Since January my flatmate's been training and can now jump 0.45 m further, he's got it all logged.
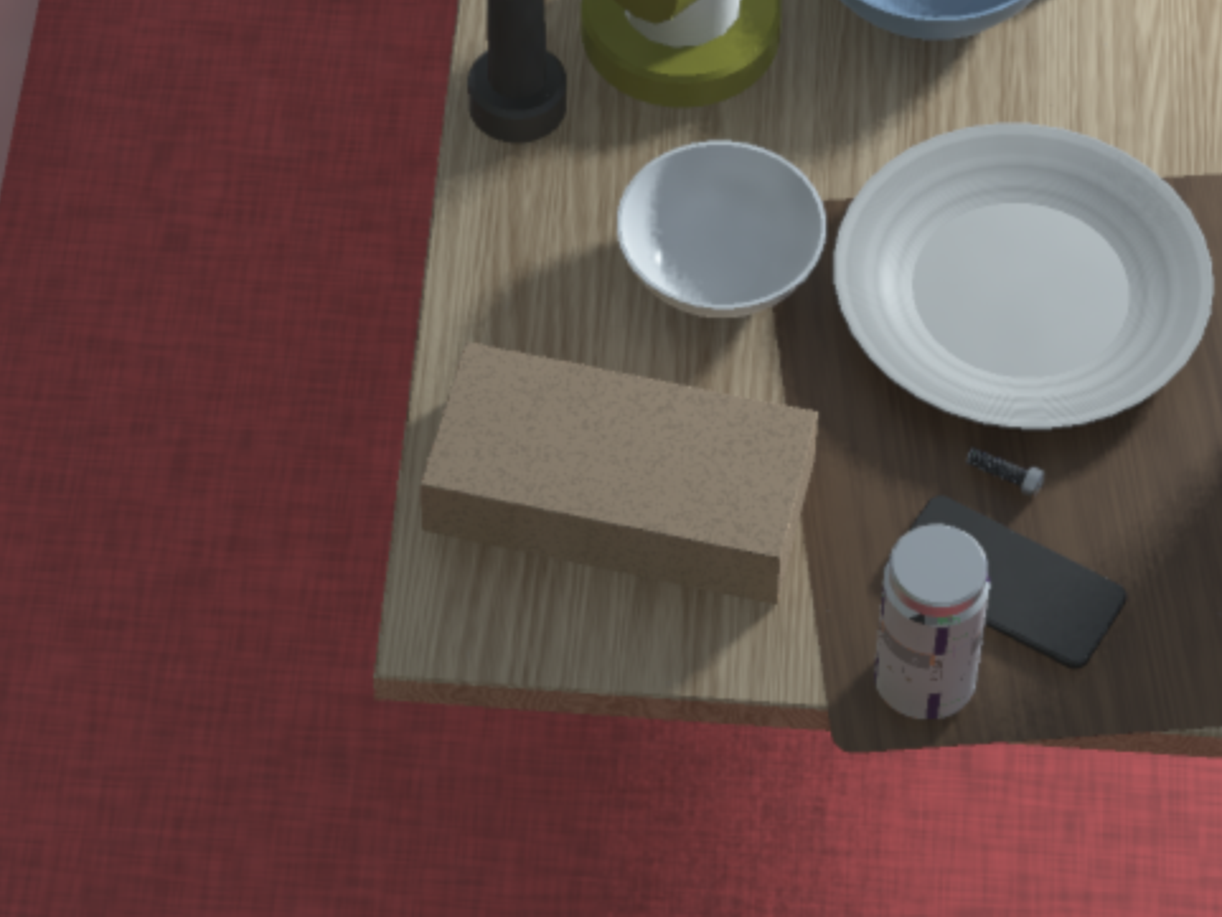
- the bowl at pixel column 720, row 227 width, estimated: 0.14 m
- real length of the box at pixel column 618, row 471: 0.24 m
